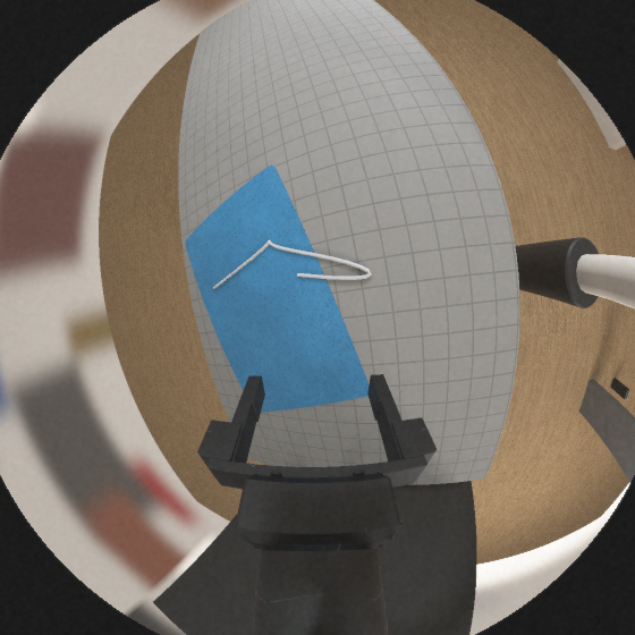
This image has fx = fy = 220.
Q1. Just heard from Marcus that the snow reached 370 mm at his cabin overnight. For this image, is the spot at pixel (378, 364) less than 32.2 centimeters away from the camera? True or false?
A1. true

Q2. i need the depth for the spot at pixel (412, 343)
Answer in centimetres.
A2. 25

